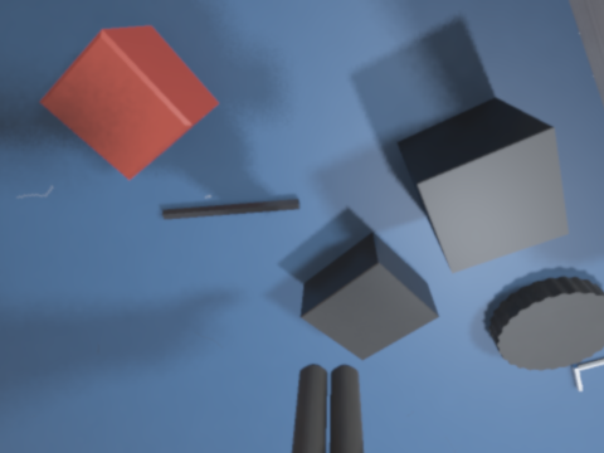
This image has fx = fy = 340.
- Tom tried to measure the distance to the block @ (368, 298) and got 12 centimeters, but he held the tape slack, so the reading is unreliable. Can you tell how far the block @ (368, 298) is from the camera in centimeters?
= 14
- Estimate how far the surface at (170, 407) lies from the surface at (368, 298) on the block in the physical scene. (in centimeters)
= 17.8
